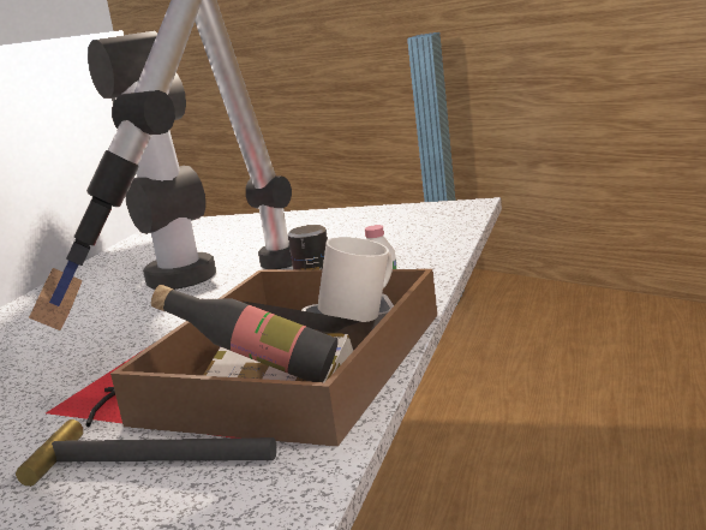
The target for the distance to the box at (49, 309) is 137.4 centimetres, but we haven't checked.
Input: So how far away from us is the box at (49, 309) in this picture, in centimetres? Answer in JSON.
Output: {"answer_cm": 116.6}
